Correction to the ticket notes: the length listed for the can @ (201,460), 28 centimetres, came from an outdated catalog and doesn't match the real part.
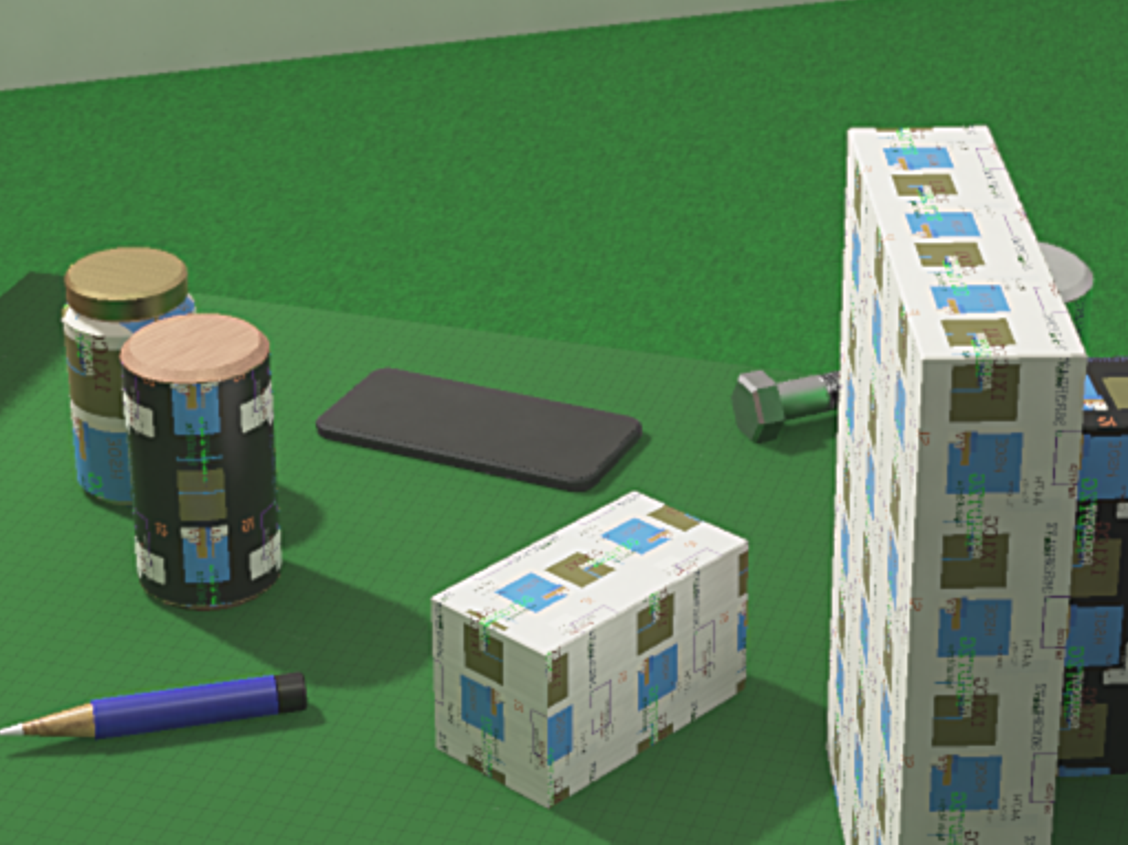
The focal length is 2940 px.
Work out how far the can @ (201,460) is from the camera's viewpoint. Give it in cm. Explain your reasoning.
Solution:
True span ≈ 13.4 cm
Endpoints: (193, 314), (209, 609)
Span in pixels = √((209 − 193)² + (609 − 314)²) = 295 px
Depth = focal length × true span ÷ span in pixels = 2940 × 13.4 ÷ 295 = 133.5 cm
